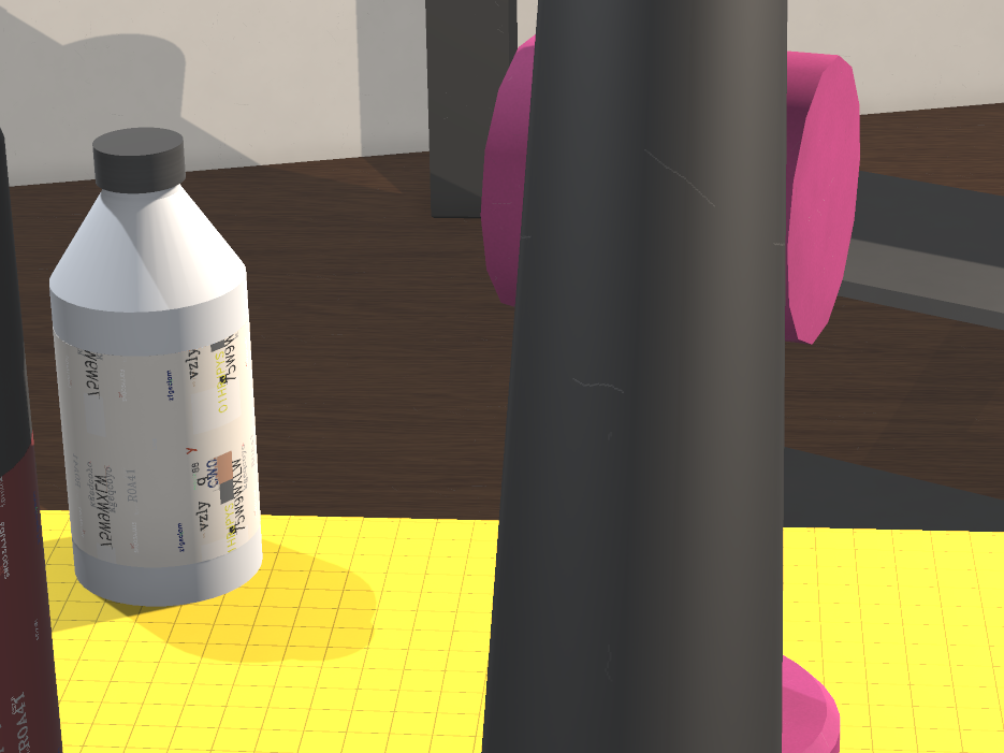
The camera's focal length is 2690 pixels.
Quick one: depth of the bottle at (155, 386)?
88.8 centimeters.

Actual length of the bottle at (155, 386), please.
16.2 centimeters.

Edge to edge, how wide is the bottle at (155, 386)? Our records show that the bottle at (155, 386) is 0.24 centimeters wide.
0.24 centimeters can't be right. It looks like about 6.5 centimeters.

